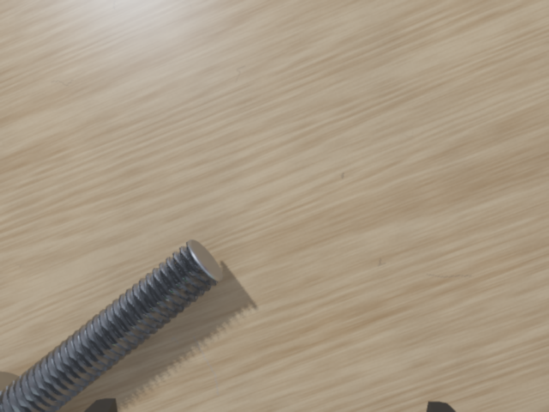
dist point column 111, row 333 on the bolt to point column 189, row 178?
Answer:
6.7 cm.
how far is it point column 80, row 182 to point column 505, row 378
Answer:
18.9 cm.
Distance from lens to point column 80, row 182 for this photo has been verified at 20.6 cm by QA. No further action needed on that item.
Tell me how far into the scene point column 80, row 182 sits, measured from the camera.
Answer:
20.6 cm.
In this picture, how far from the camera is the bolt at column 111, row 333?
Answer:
17.6 cm.
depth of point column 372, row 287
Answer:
19.3 cm.
